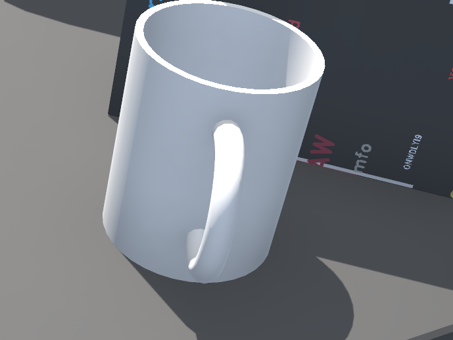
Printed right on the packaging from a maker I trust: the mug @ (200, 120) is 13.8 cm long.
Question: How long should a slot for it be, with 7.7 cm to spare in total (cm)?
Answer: Going by the figure you gave, it's 21.5 cm.

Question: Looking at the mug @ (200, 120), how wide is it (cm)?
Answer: 8.6 cm

